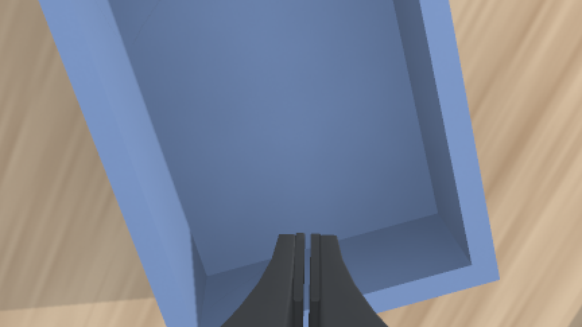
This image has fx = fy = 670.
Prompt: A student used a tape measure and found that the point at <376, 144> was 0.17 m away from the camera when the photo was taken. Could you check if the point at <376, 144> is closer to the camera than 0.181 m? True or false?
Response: true

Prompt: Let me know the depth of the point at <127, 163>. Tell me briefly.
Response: 0.137 m from the camera.

